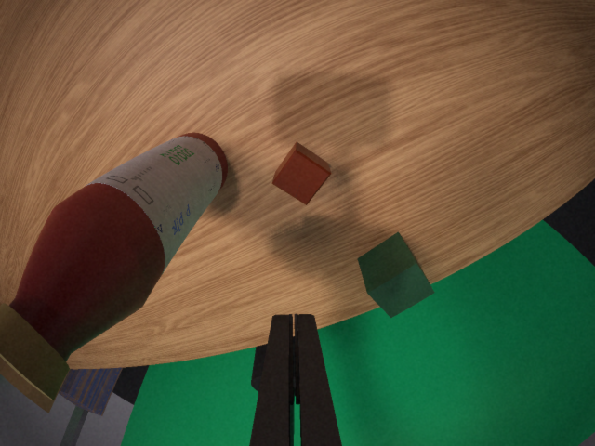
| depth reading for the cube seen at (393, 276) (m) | 0.173 |
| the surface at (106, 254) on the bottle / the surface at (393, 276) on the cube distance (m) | 0.175 |
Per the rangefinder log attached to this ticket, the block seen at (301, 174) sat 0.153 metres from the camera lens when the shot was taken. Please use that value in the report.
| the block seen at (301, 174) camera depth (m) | 0.153 |
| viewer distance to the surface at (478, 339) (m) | 0.403 |
